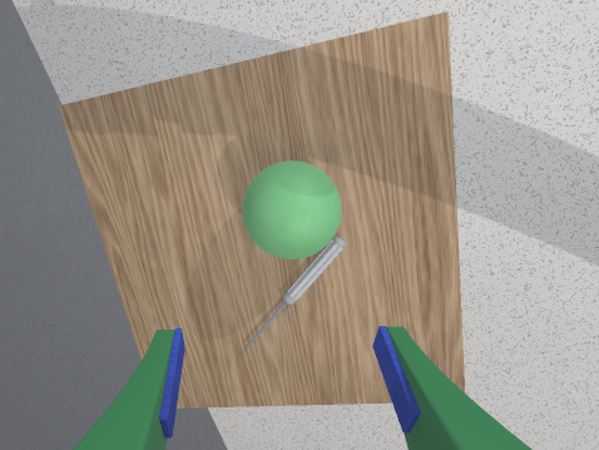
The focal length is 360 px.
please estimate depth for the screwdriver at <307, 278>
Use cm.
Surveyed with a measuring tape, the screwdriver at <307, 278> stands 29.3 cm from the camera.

29.3 cm.

